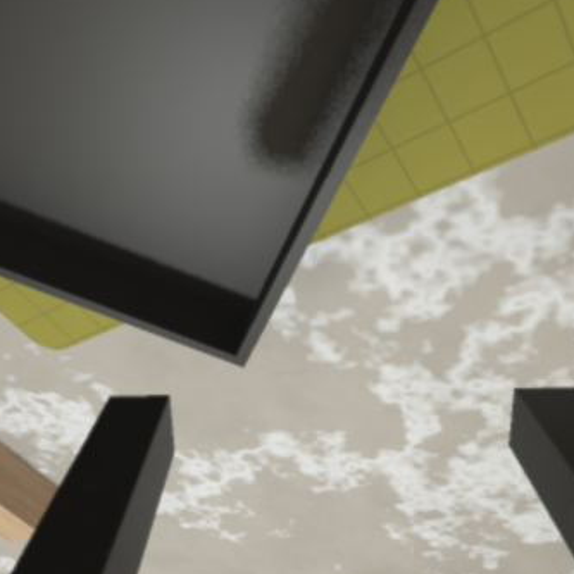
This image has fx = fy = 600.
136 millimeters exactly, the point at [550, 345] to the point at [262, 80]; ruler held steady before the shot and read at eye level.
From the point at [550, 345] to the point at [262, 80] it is 136 millimeters.
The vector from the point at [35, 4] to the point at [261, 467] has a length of 219 millimeters.
